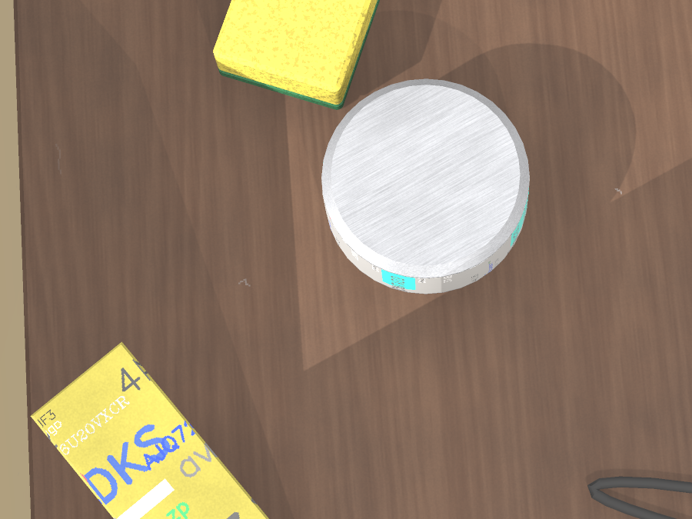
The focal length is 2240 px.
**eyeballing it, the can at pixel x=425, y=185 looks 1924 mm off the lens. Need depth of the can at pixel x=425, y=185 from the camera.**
About 909 mm.

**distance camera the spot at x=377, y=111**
About 918 mm.

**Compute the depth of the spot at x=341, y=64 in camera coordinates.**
About 933 mm.

